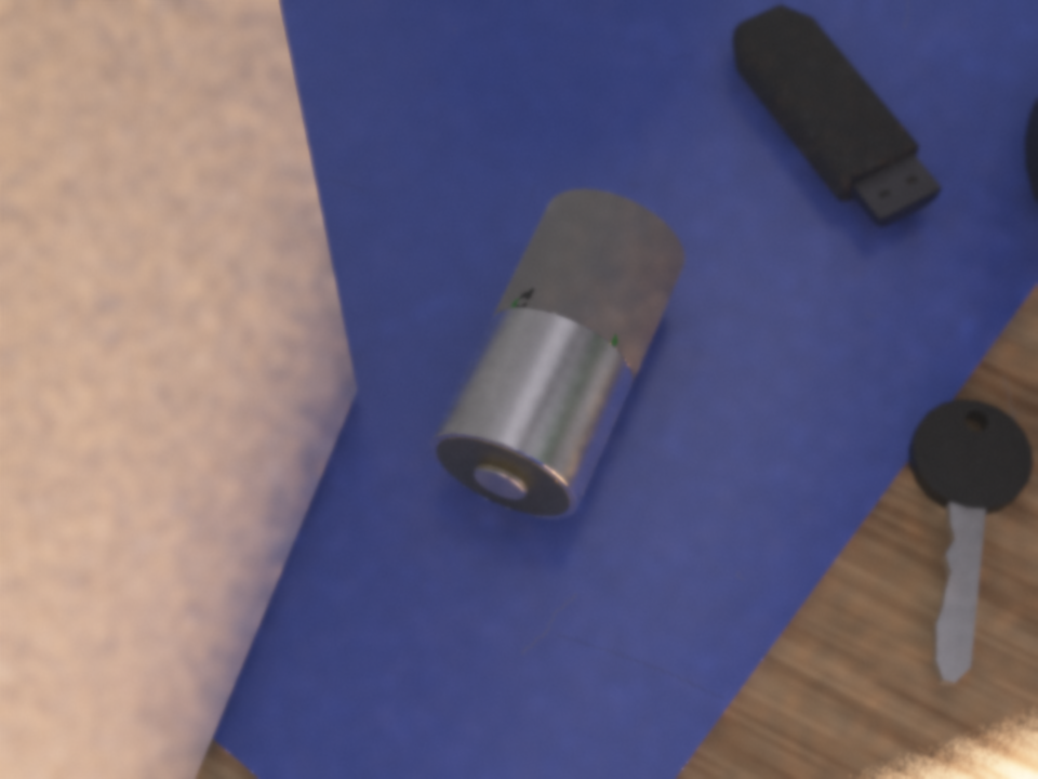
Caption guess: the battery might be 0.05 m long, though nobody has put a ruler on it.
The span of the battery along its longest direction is 0.055 m.
